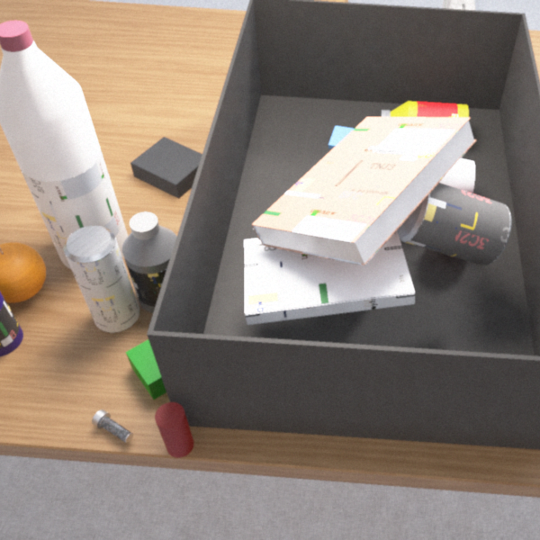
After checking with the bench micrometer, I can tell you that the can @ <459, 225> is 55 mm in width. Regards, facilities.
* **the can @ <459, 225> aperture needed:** 55 mm
